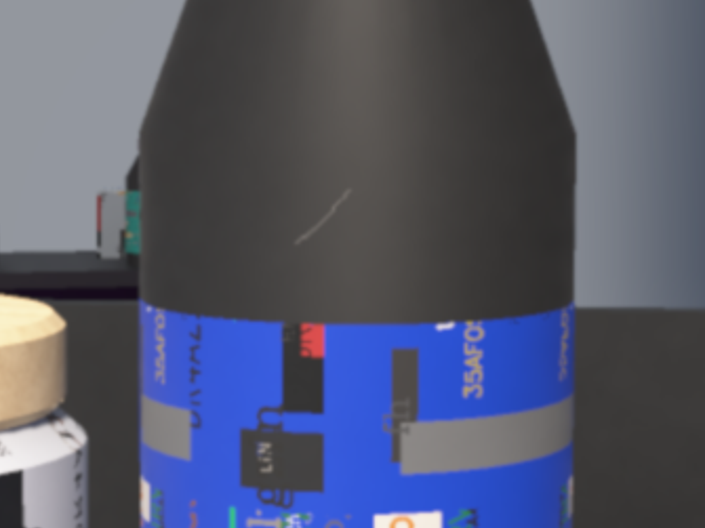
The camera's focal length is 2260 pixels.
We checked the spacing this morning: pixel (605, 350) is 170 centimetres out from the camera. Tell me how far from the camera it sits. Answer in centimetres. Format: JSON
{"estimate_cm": 170}
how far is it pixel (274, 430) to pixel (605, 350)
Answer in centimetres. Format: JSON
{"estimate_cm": 137}
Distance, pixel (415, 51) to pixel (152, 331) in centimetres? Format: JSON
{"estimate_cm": 6.3}
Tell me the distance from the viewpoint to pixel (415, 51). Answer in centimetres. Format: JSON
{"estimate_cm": 34.4}
